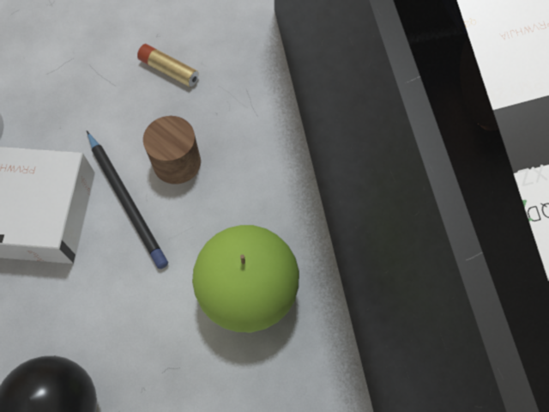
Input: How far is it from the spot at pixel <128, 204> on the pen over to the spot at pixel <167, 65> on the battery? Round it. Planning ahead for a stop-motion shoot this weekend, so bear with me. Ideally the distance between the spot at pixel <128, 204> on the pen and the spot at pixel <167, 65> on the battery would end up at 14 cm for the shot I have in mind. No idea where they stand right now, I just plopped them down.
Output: Straight line: 12 cm.
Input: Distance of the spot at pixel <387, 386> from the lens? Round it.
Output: Roughly 32 cm.
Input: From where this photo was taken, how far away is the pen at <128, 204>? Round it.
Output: 42 cm from the camera.
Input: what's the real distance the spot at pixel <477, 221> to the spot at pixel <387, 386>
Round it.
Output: Roughly 16 cm.
